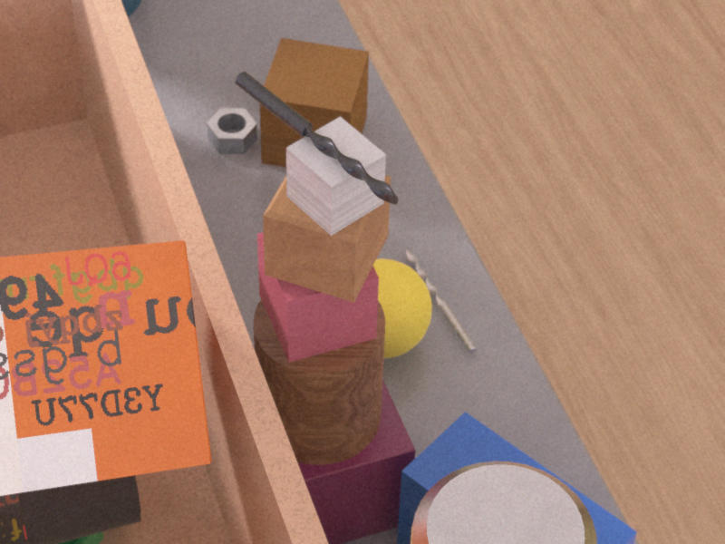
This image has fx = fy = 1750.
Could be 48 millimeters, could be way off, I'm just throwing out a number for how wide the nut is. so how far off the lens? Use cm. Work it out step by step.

Physical size ≈ 2.2 cm
Opposite edges: (207, 131), (256, 131)
Apparent size = 256 − 207 = 49 px
Depth = focal length × physical size ÷ apparent size = 1750 × 2.2 ÷ 49 = 78.6 cm
